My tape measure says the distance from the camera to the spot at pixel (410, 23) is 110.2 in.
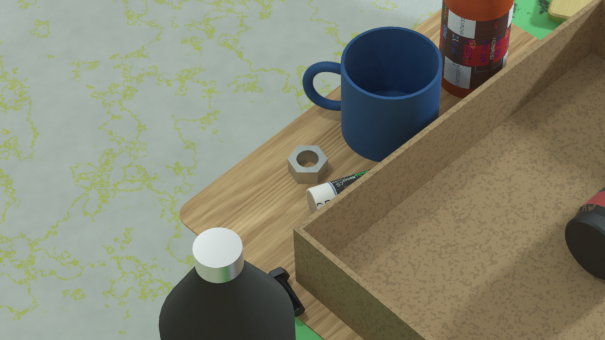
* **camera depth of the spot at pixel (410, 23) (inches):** 110.2
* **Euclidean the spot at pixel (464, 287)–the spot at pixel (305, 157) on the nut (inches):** 9
